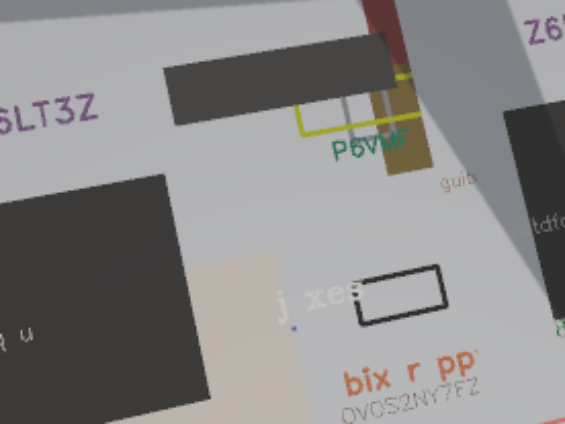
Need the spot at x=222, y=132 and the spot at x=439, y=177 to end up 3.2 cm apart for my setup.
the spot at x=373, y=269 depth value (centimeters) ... 12.9
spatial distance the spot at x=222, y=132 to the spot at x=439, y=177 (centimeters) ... 4
